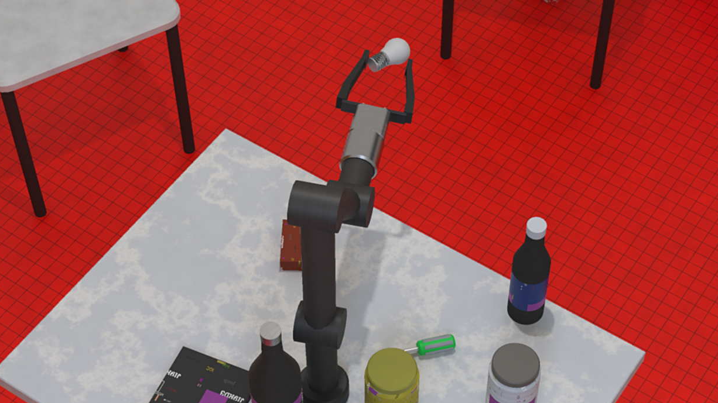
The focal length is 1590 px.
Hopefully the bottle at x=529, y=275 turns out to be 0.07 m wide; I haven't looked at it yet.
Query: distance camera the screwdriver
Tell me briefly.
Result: The depth is 2.53 m.
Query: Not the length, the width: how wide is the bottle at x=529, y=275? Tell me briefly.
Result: 0.06 m
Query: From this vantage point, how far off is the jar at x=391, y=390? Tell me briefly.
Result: 2.36 m or so.
